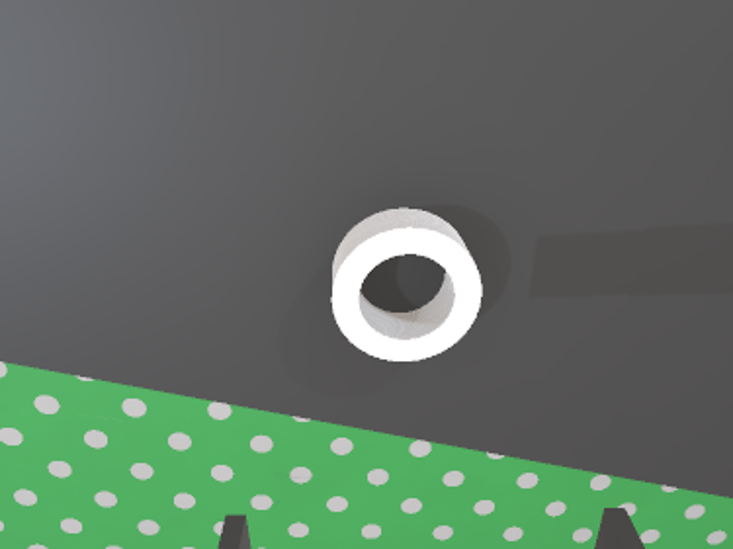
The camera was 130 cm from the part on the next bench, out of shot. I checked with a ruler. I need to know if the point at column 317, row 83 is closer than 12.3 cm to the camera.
No.
